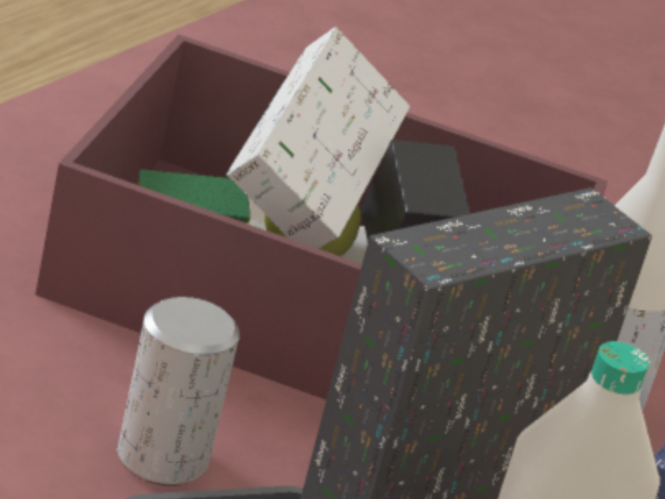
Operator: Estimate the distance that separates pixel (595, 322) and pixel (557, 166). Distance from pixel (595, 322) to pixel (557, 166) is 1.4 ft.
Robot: 1.4 ft
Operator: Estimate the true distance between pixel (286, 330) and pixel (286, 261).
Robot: 0.2 ft
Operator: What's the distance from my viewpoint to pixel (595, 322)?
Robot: 4.6 ft
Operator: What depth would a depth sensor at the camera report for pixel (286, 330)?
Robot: 5.5 ft
